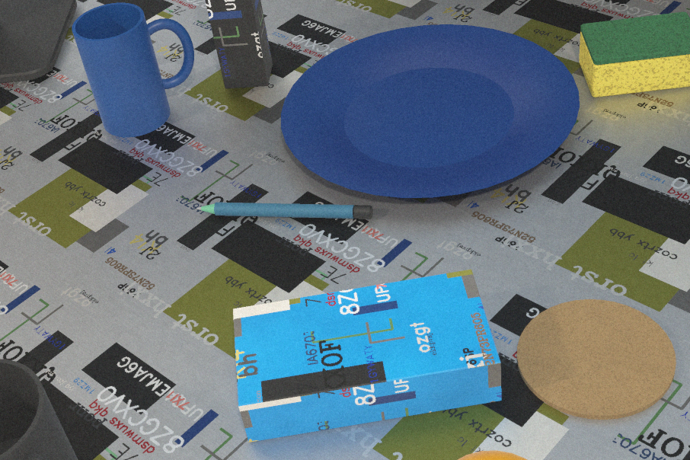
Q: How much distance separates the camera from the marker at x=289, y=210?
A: 84.4 centimetres
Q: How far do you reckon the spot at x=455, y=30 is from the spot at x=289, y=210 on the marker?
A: 28.5 centimetres
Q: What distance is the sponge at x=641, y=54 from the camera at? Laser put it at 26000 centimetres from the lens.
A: About 89.8 centimetres, going by the photo. Is 26000 centimetres a typo?
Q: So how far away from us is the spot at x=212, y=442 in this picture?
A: 68.7 centimetres
